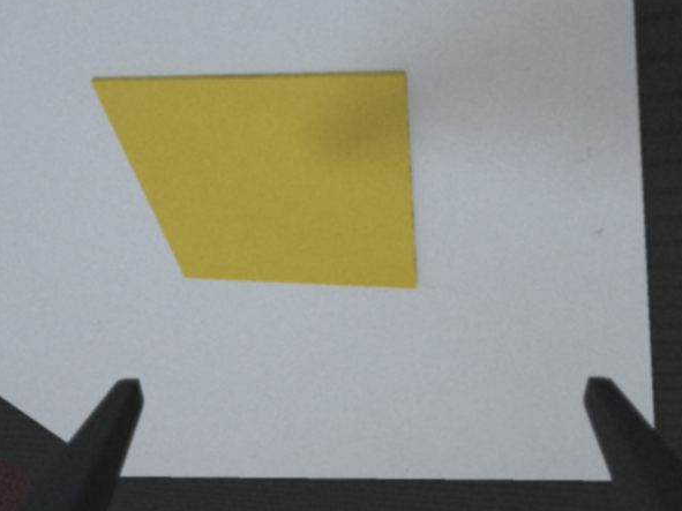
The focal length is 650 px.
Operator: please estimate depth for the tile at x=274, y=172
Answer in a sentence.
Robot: The camera is 7.8 in from the tile at x=274, y=172.
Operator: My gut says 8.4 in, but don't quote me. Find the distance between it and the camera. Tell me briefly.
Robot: 7.8 in from the camera.
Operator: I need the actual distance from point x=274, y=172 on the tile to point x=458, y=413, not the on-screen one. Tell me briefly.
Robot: 6.4 in
